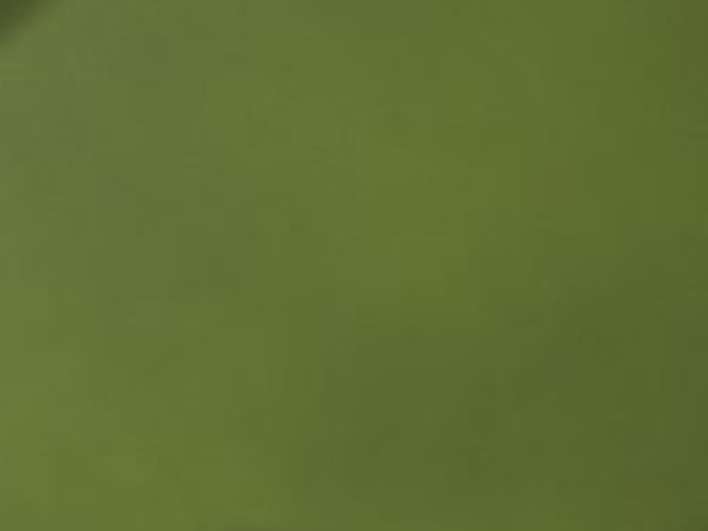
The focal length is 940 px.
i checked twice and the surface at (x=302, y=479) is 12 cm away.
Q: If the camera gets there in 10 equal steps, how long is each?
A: 1.2 cm
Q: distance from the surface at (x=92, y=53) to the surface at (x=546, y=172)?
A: ~5.3 cm
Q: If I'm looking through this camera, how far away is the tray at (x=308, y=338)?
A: ~11.5 cm
